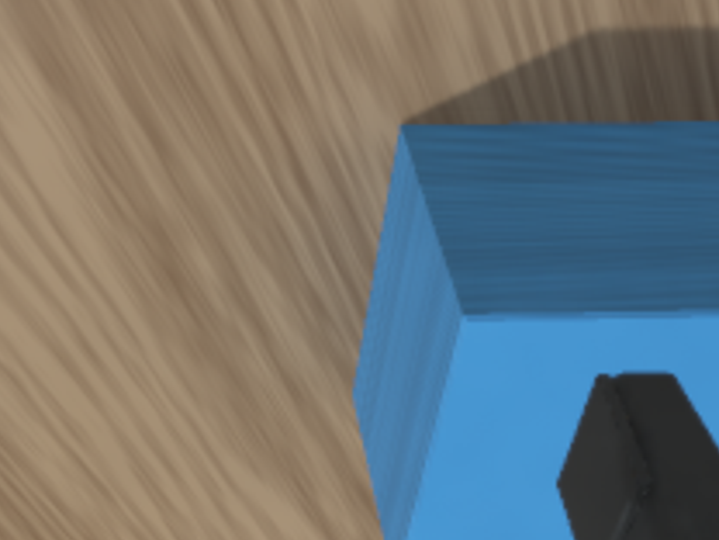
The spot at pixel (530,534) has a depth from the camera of 23.9 centimeters.
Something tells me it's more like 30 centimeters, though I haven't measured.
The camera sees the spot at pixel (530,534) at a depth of 23.9 centimeters.
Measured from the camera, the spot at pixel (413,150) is 23.1 centimeters away.
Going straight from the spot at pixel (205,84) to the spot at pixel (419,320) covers 5.8 centimeters.
